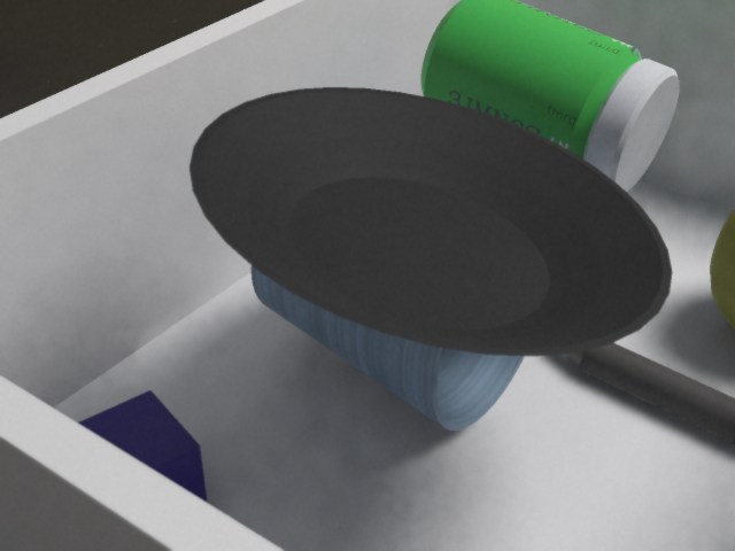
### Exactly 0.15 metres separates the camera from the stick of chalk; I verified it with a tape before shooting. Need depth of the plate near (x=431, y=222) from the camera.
Roughly 0.359 metres.

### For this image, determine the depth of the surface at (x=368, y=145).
Its depth is about 0.381 metres.

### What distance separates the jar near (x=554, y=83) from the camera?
Depth: 0.423 metres.

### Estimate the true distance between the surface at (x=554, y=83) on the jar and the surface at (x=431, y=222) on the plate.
It comes to 0.101 metres.

